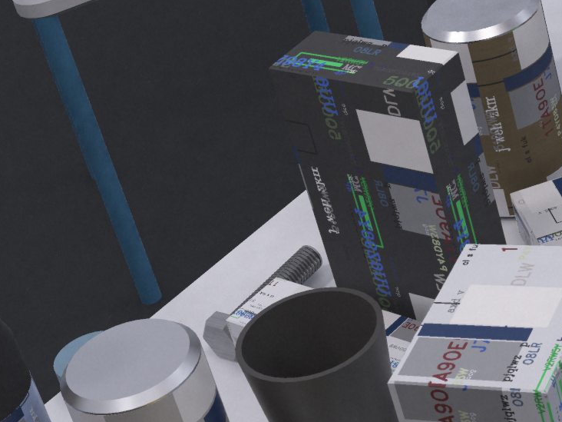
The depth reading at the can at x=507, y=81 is 102.7 centimeters.
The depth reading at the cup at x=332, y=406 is 85.3 centimeters.
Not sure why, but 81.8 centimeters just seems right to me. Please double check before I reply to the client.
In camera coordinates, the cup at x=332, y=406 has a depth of 85.3 centimeters.
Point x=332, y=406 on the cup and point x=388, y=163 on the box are 12.9 centimeters apart.
